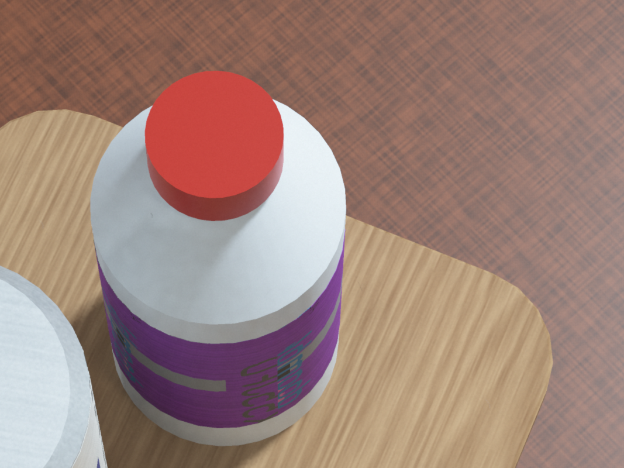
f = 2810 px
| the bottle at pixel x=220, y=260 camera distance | 62.1 centimeters |
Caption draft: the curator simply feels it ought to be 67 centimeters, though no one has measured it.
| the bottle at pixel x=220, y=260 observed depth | 62.1 centimeters |
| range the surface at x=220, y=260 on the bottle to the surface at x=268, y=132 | 3.3 centimeters |
